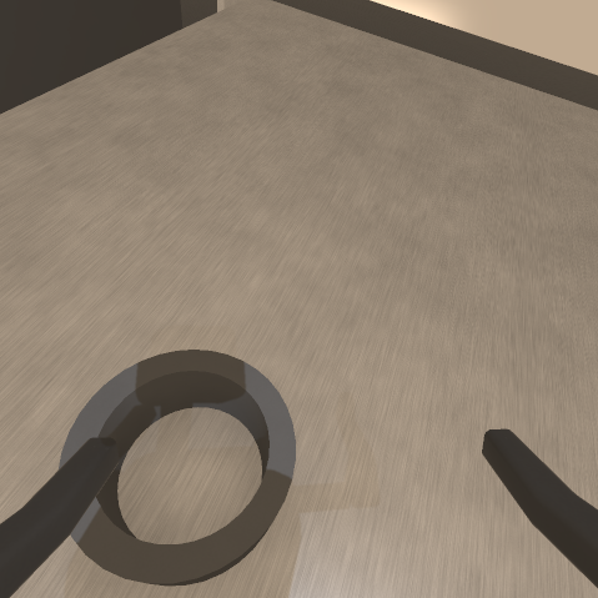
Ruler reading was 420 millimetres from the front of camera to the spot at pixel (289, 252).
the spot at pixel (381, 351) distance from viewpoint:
357 millimetres
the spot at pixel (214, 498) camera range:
260 millimetres
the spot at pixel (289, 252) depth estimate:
420 millimetres
